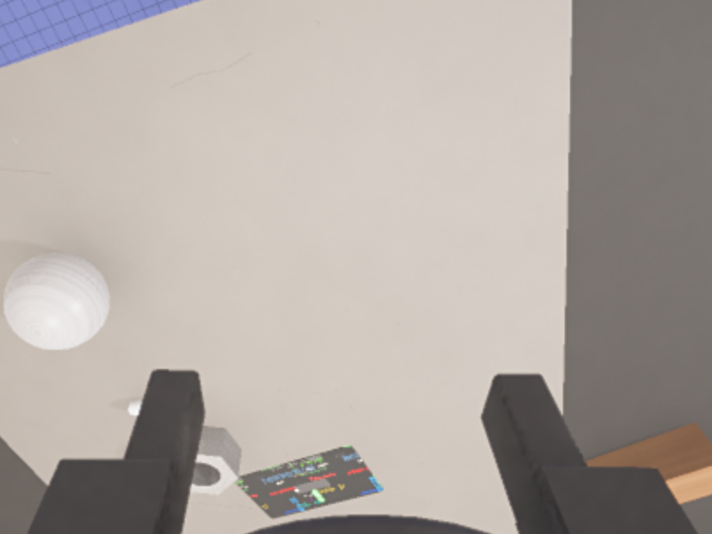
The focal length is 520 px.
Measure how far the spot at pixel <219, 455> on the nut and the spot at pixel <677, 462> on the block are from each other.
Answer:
approximately 25.5 cm
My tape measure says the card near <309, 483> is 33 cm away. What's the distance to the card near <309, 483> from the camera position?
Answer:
33 cm
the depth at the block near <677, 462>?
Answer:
approximately 30.4 cm
